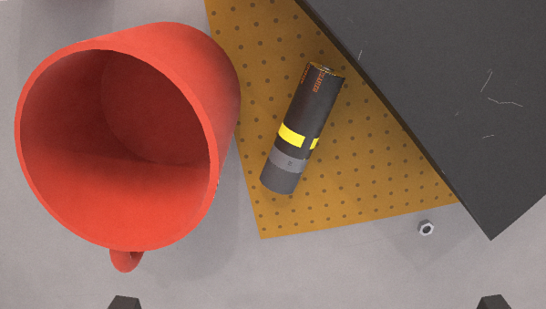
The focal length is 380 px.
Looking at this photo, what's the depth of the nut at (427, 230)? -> 9.3 inches
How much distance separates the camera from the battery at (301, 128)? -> 7.4 inches
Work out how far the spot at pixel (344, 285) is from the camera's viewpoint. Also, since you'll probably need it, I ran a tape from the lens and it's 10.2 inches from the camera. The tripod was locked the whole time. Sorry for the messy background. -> 10.2 inches
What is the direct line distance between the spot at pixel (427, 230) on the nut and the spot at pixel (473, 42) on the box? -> 6.1 inches
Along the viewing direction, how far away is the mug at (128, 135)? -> 8.2 inches
